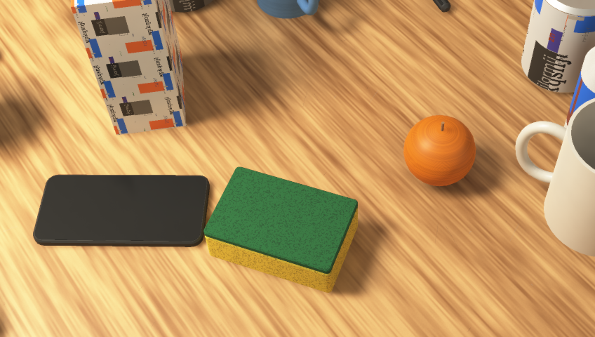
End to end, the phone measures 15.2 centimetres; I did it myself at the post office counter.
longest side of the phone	15.2 centimetres
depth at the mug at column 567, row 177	70.1 centimetres
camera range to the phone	79 centimetres
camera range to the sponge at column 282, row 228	73.3 centimetres
